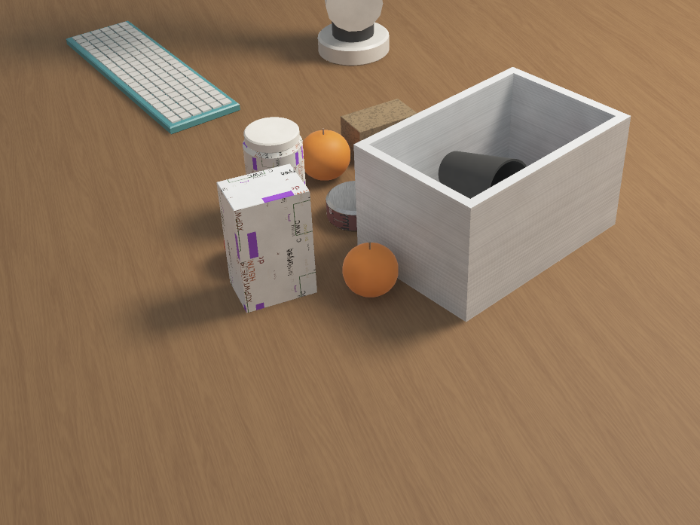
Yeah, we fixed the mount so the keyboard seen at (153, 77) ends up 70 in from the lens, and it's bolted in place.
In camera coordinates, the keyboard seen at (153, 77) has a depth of 70 in.
